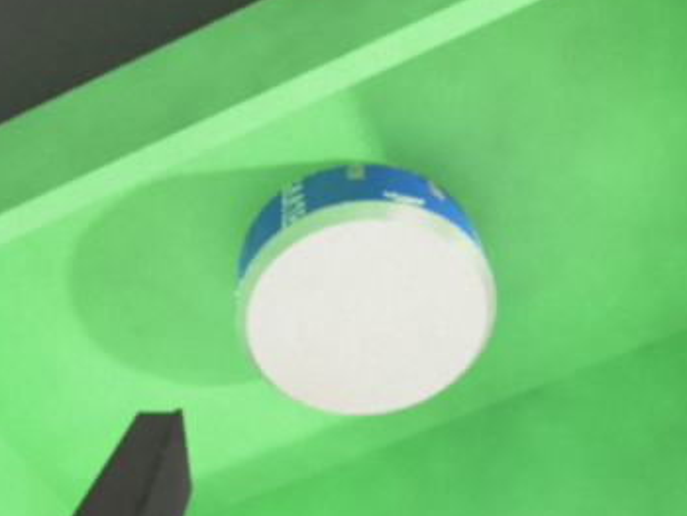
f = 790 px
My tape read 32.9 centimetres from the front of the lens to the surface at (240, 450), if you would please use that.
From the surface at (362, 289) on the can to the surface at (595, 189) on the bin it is 9.3 centimetres.
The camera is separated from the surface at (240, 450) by 32.9 centimetres.
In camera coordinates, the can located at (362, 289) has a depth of 24.7 centimetres.
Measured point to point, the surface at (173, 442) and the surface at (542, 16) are 17.6 centimetres apart.
